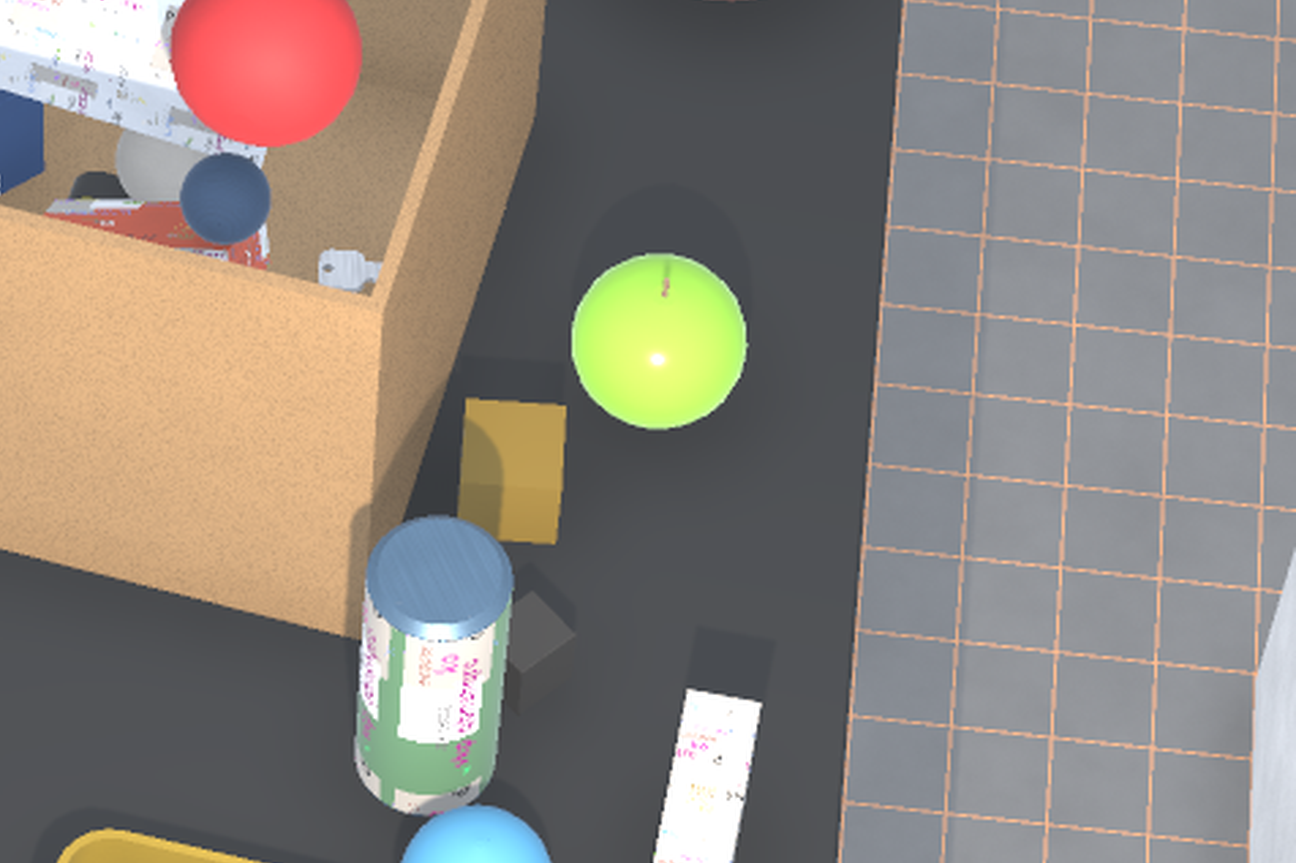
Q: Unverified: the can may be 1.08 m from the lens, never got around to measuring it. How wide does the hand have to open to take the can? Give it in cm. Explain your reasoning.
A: Distance ~ 220.7 cm
Opposite edges: (360, 661), (501, 670)
Apparent size = sqrt((501 - 360)**2 + (670 - 661)**2) = 141 px
Focal length ~ 6070 px
Actual size = distance * apparent size / focal length = 220.7 * 141 / 6070 = 5.1 cm
